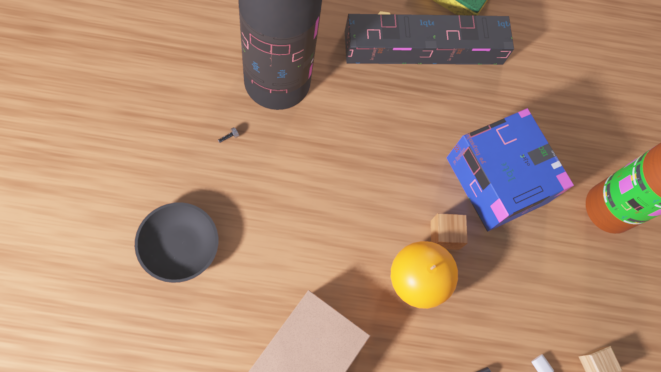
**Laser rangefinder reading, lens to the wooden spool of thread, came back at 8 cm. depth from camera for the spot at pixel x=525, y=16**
approximately 78.6 cm

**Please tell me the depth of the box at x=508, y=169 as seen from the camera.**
approximately 64.6 cm

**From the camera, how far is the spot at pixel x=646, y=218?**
approximately 64.8 cm

